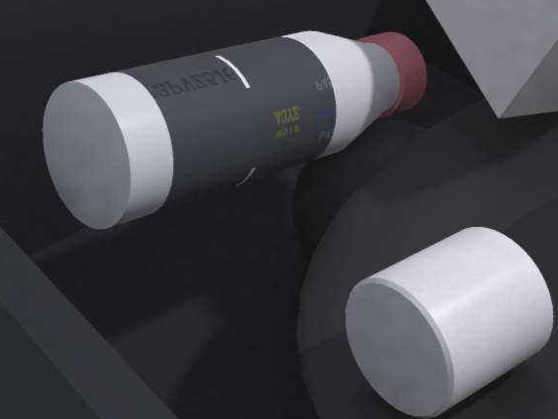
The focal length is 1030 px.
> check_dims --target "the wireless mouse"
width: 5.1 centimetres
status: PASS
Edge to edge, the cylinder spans 3.6 centimetres.
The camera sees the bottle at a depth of 30.1 centimetres.
